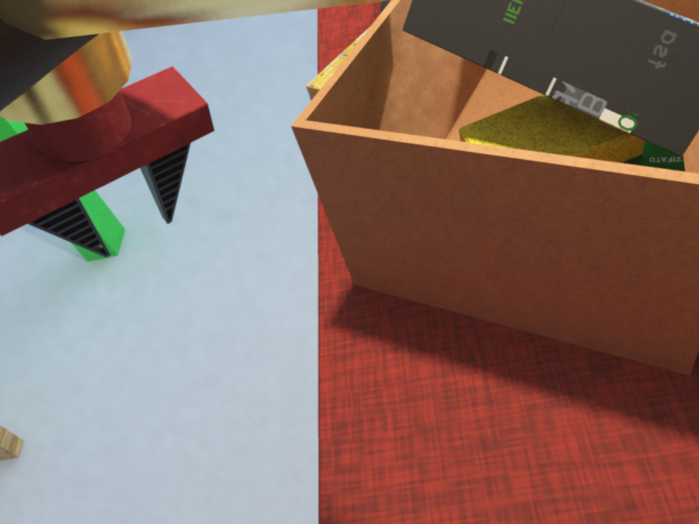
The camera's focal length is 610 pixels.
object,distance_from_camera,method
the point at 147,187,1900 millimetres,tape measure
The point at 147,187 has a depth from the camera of 1900 millimetres.
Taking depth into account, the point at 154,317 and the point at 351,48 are 1146 millimetres apart.
